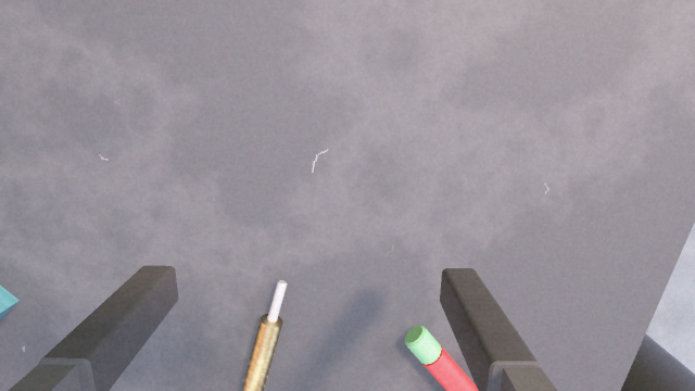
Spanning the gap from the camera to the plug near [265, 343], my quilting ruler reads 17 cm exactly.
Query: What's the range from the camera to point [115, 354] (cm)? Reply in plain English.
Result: It's 9.1 centimetres away.
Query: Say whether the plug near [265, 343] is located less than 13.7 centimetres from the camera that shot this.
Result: no
